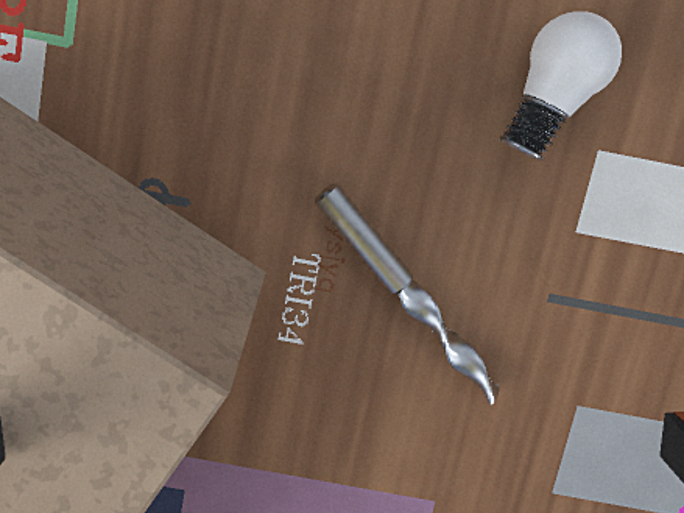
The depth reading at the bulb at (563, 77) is 14.9 cm.
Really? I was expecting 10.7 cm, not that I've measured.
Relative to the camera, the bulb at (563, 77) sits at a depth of 14.9 cm.
